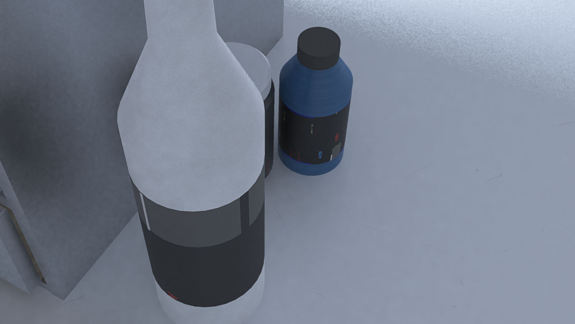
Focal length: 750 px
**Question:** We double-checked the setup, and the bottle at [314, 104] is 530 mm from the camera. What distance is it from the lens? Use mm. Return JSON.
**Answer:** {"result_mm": 530}

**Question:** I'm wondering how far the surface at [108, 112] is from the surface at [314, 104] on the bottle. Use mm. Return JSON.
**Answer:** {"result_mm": 143}

